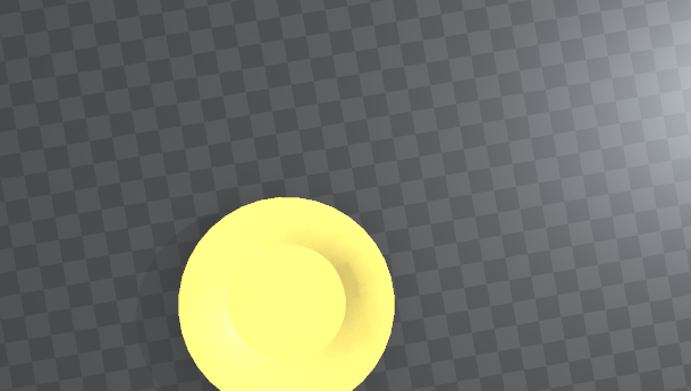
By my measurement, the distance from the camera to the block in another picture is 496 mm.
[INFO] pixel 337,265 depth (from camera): 407 mm
